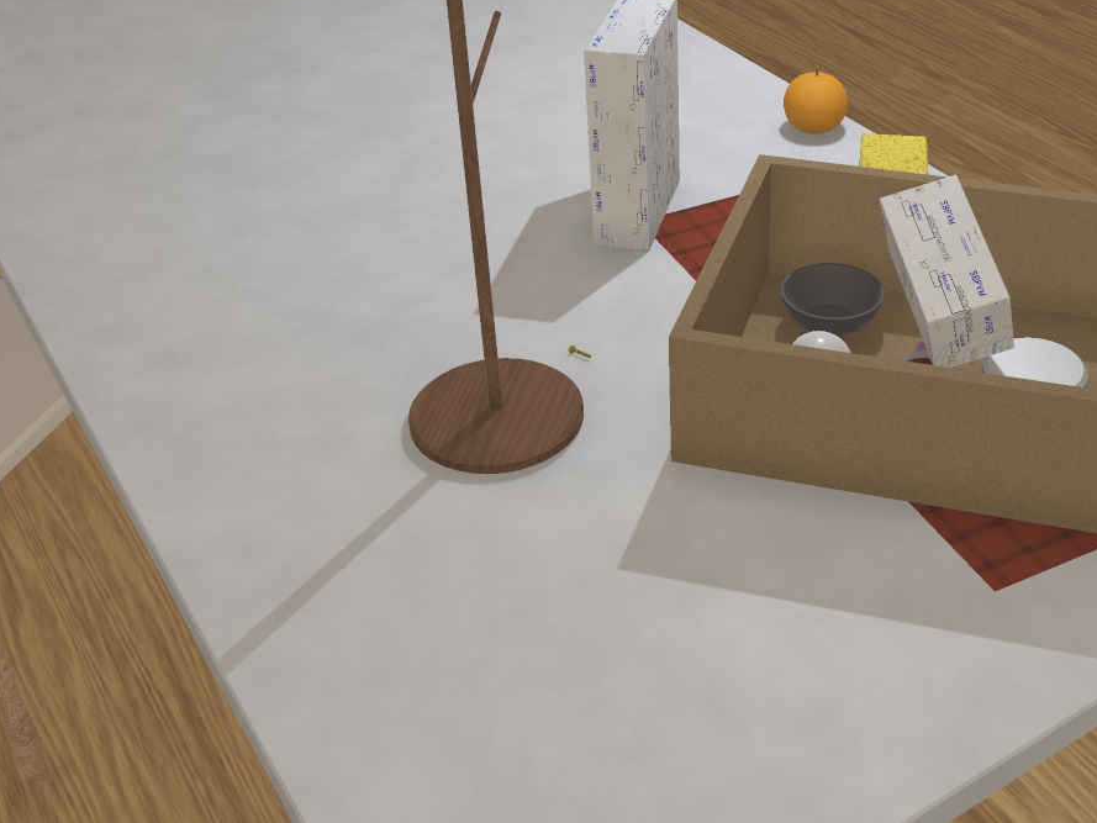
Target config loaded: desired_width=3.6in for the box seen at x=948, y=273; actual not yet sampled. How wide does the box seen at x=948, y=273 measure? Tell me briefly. The box seen at x=948, y=273: about 2.9in.
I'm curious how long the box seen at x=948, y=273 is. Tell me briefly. 5.8in, roughly.
